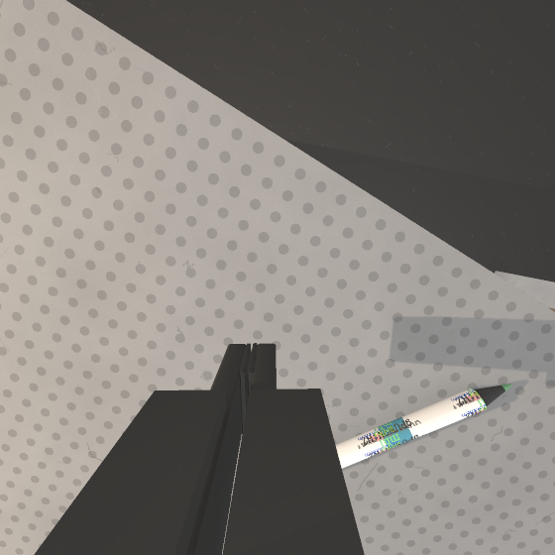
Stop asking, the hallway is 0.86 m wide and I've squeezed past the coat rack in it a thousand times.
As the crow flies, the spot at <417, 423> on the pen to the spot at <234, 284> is 0.118 m.
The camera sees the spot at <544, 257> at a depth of 0.871 m.
